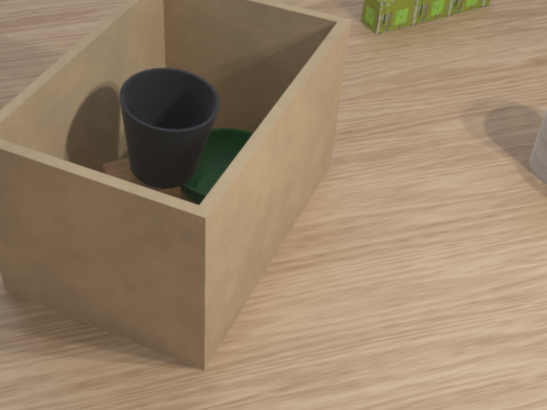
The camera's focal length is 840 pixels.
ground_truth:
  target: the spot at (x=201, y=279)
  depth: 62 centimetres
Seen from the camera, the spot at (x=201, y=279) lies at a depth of 62 centimetres.
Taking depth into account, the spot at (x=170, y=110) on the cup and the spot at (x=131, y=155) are 6.3 centimetres apart.
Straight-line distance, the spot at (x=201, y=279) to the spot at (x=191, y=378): 10.9 centimetres.
